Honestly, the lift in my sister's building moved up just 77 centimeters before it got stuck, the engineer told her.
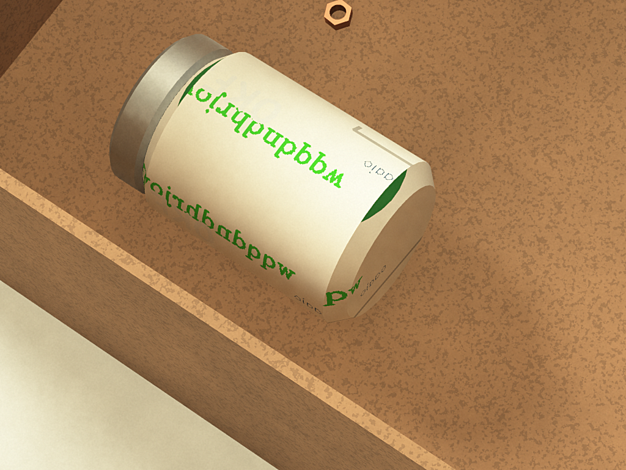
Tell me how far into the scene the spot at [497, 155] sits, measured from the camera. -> ~77 centimeters
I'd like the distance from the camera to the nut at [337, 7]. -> ~80 centimeters
